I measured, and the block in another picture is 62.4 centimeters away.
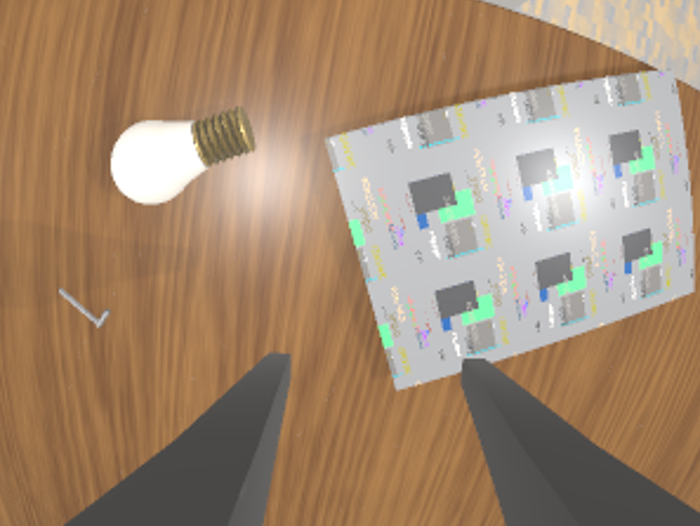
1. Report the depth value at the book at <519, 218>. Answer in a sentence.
The z-distance from the camera to the book at <519, 218> is 25.4 centimeters.
